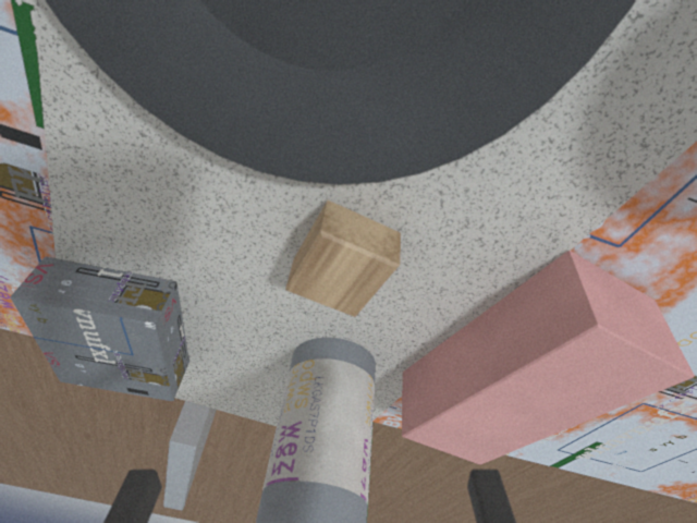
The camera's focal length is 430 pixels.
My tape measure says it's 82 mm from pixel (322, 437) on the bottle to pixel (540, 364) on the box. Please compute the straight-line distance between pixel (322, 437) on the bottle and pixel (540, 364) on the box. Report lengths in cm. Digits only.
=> 8.2
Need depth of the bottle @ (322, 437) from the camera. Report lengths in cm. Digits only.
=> 16.2
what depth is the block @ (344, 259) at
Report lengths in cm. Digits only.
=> 13.5
